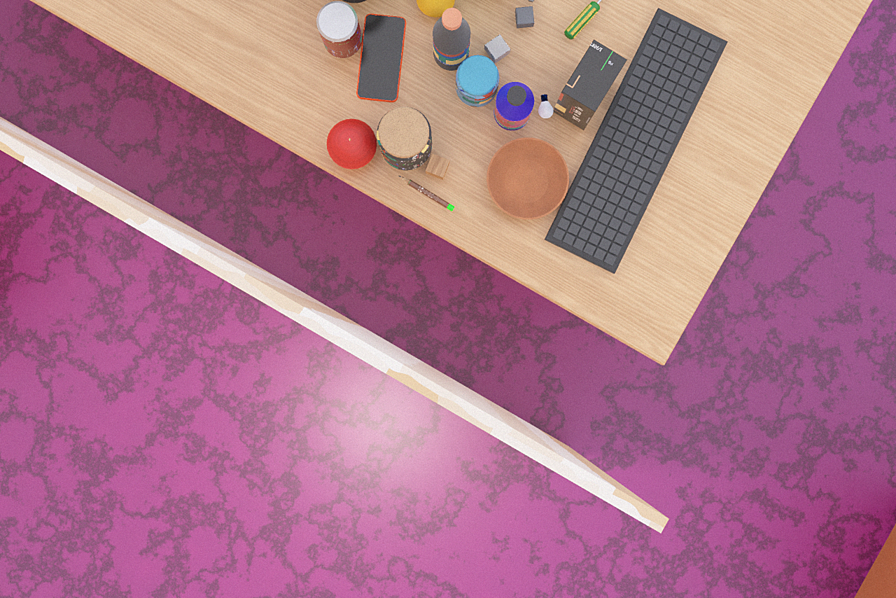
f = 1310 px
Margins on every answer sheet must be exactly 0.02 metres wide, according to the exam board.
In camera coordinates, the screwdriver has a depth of 2.19 metres.
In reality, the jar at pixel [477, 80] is 0.07 metres wide.
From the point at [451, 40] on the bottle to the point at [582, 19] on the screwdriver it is 0.27 metres.
